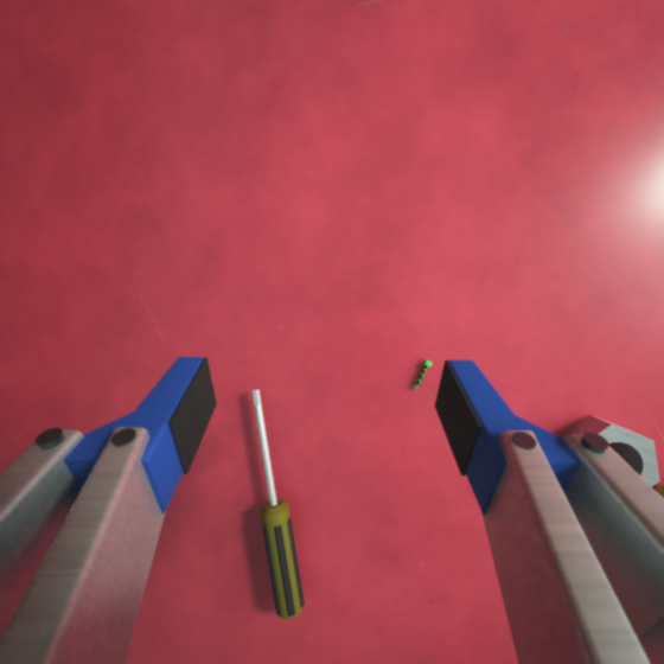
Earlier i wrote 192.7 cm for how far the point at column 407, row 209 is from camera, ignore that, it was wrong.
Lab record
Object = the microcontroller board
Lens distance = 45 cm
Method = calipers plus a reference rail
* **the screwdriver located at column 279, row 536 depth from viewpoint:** 21.2 cm.
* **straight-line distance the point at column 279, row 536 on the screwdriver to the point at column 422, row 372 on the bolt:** 13.6 cm.
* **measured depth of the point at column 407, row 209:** 21.4 cm.
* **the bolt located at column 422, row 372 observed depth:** 21.3 cm.
